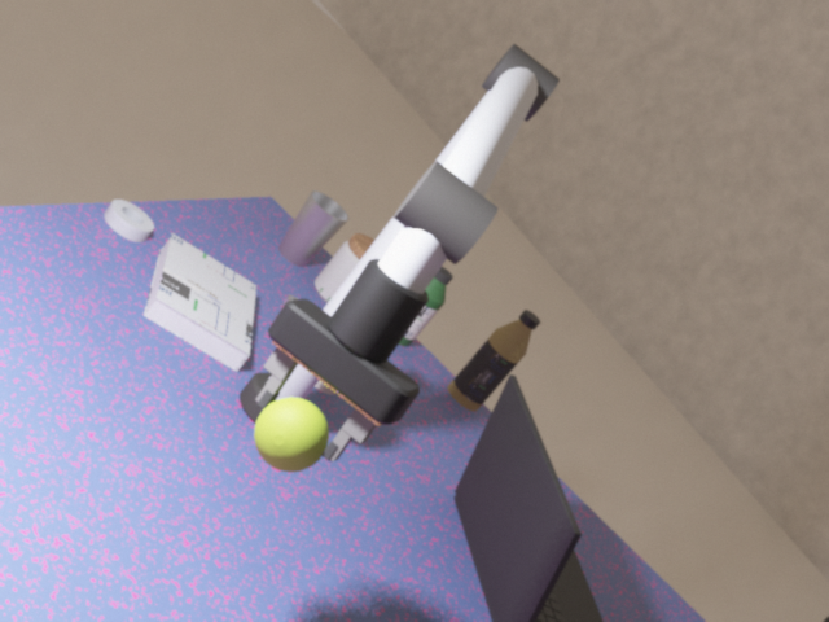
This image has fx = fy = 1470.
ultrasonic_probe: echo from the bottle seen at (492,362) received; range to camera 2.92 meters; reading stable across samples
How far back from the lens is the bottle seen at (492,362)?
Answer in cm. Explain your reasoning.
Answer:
Distance = 292.0 cm (from the question)
So the depth is 292.0 cm.
